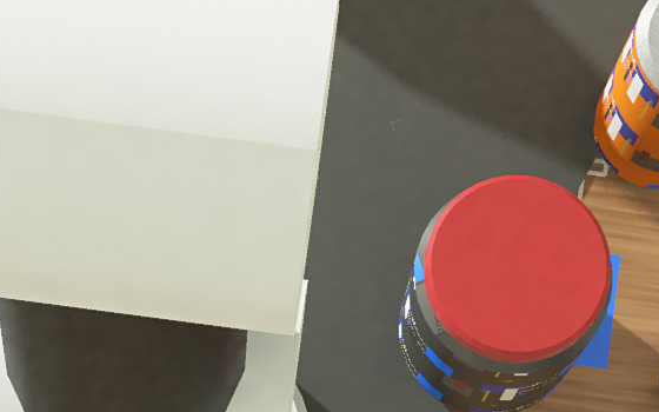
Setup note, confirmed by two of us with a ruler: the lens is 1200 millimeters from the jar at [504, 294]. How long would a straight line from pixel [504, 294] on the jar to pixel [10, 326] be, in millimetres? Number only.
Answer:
294
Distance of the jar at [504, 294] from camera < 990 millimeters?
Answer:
No
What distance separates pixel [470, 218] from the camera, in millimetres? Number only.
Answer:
1208
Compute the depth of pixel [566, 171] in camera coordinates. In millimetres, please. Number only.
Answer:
1392
